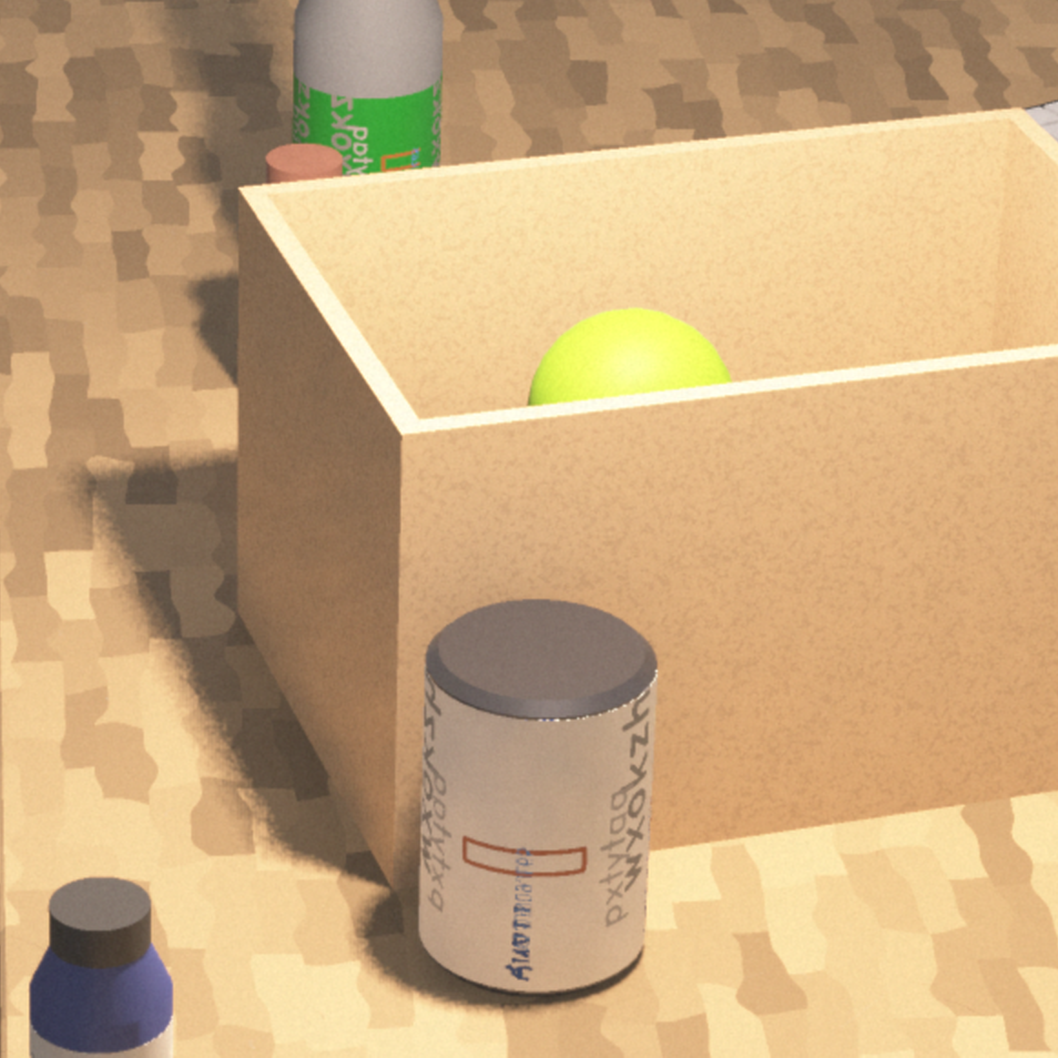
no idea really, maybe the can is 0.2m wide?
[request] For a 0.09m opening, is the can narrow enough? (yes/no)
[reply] Yes.
